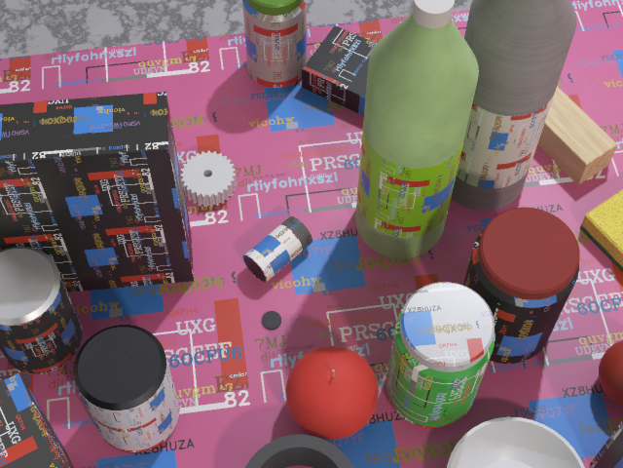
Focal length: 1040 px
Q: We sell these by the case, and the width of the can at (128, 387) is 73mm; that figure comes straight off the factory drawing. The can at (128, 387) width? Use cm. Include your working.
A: Physical span ≈ 7.3 cm (given)
There's nothing to calculate: the width is 7.3 cm.
